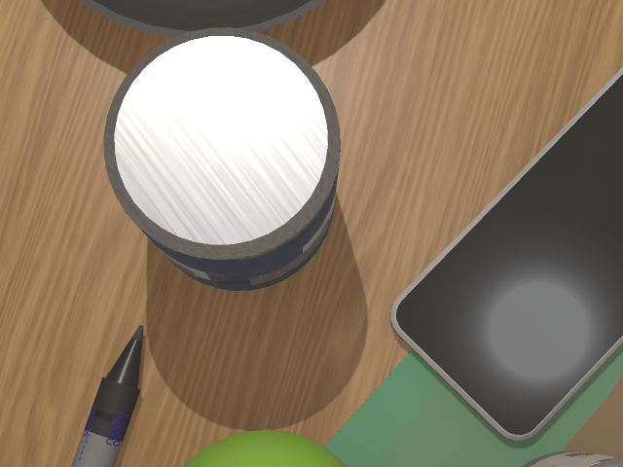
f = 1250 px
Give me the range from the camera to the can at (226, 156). ~0.384 meters
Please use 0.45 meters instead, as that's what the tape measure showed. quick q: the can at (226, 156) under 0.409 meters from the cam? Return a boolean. false
